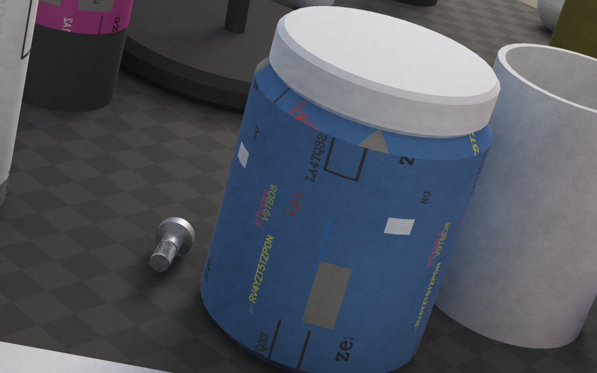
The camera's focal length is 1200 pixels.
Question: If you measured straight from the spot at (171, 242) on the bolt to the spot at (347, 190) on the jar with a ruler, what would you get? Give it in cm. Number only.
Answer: 10.1

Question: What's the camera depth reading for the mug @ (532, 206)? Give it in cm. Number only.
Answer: 45.4

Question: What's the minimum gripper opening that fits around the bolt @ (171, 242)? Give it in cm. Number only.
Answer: 1.4

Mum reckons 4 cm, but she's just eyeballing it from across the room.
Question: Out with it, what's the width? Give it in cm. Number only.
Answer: 1.4

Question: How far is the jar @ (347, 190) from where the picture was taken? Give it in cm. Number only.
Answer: 38.4

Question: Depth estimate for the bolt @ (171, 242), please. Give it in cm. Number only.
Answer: 45.9

